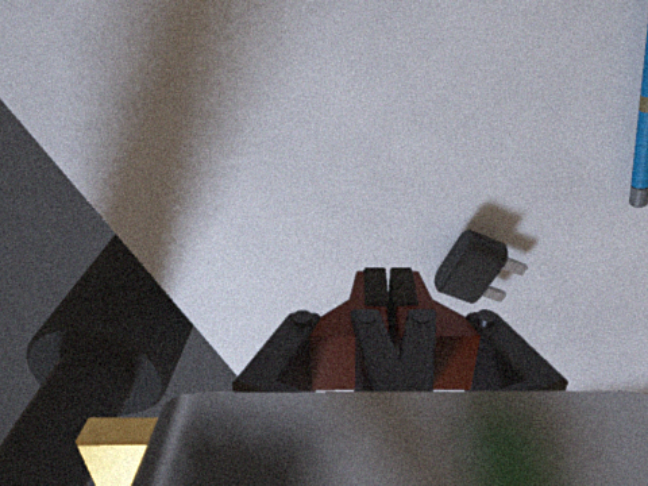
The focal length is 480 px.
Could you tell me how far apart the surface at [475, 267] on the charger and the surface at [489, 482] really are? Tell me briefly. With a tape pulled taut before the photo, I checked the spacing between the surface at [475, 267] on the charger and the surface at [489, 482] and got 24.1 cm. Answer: 24.1 cm
